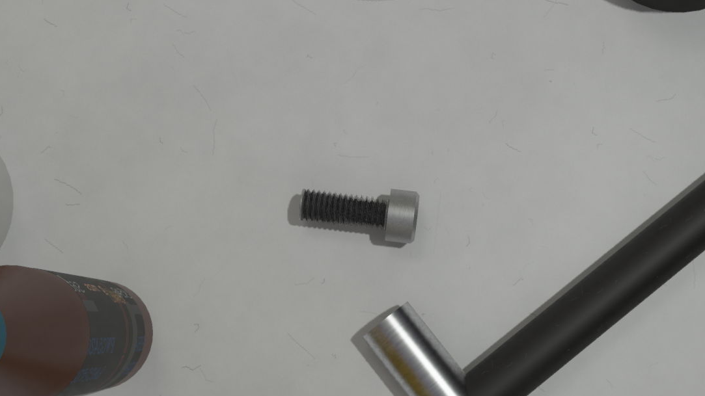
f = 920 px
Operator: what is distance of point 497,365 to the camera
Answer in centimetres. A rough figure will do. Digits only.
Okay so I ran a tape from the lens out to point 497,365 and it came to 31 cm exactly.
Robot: 31
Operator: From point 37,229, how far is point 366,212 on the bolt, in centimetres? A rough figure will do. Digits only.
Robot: 12
